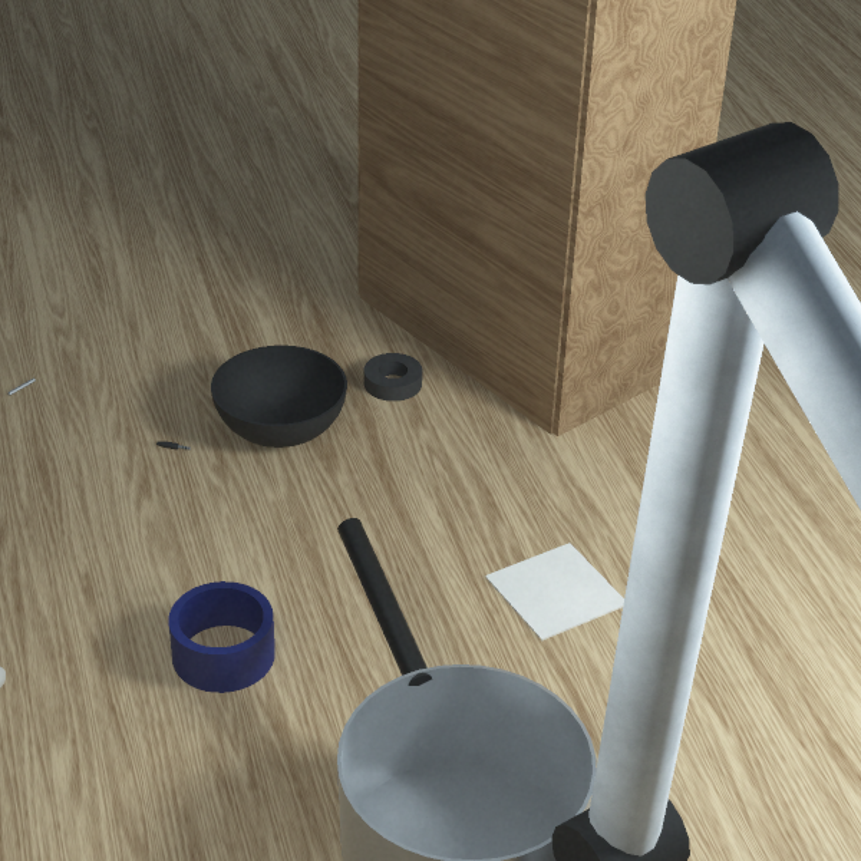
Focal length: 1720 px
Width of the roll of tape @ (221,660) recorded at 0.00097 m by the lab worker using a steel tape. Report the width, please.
It looks closer to 0.09 m, so I'd double-check that 0.00097 m.

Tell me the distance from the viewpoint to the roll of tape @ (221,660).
about 1.51 m

